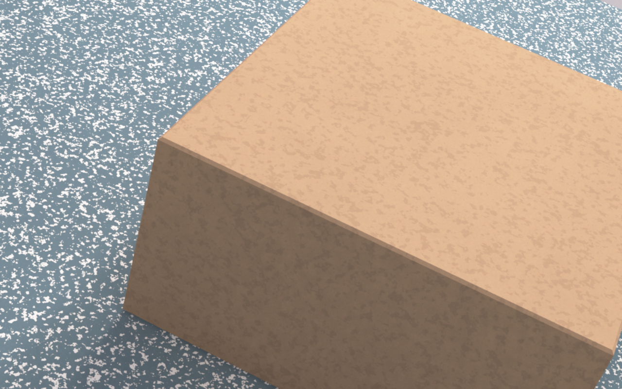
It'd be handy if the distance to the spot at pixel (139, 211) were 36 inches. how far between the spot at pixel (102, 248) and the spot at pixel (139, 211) 0.9 inches
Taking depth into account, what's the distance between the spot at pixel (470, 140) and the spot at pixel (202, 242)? 3.2 inches
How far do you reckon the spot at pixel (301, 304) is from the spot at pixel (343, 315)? 0.5 inches
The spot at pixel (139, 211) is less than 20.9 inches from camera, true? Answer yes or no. Yes
